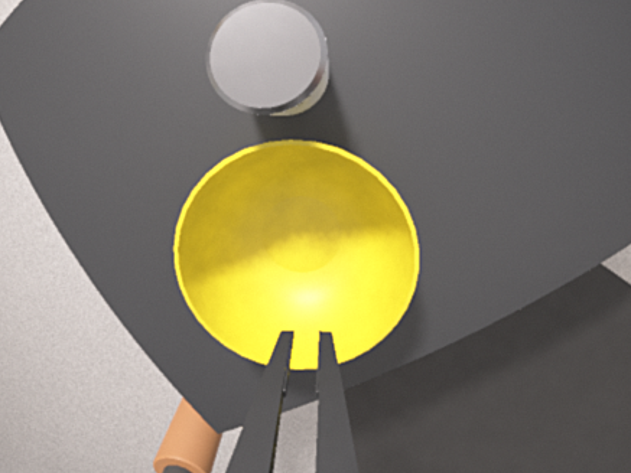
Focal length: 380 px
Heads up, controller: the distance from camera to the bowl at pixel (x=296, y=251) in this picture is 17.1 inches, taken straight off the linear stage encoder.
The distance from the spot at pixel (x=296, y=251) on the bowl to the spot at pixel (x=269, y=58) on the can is 9.3 inches.
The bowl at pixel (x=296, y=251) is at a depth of 17.1 inches.
